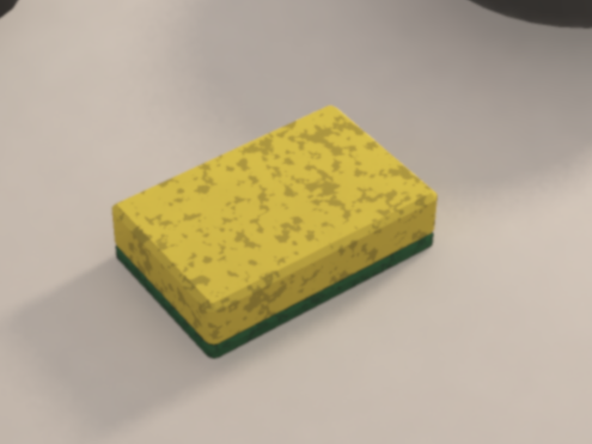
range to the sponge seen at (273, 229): 523 mm.
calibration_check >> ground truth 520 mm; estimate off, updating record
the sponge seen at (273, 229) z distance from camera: 520 mm.
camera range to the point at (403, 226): 531 mm.
